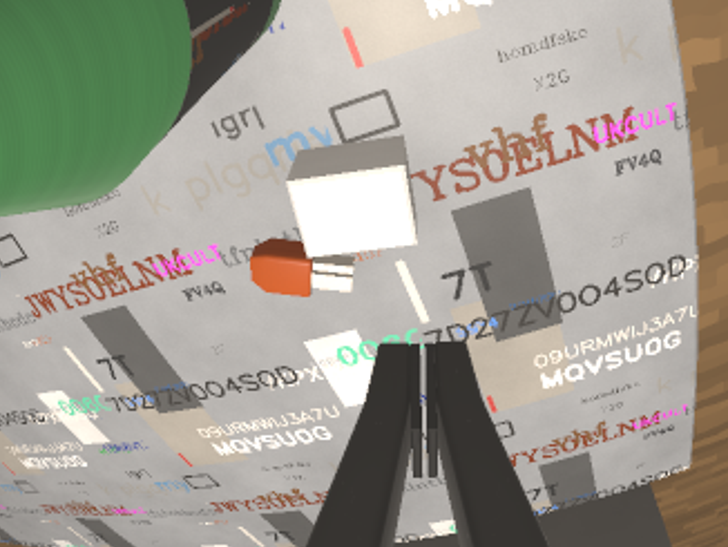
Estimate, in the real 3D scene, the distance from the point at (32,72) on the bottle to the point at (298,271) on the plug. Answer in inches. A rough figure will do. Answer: 6 inches
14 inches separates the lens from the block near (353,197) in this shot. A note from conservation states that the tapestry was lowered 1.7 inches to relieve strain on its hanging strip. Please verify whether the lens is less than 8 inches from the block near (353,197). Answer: no
